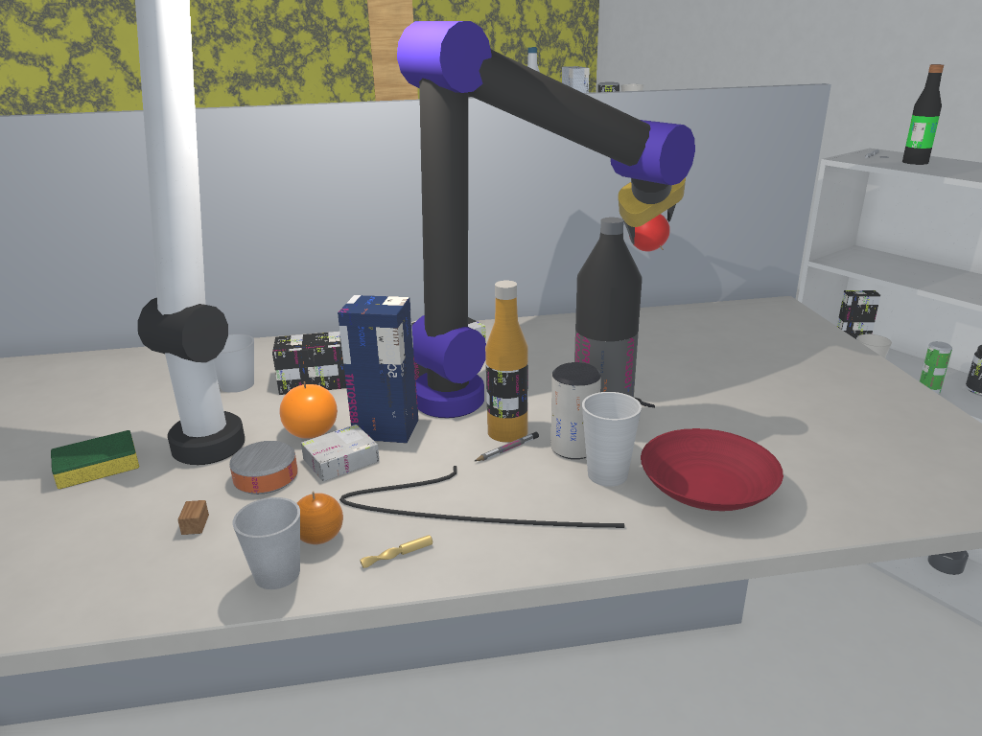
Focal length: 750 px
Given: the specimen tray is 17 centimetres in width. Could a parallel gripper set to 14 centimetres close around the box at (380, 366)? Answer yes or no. yes
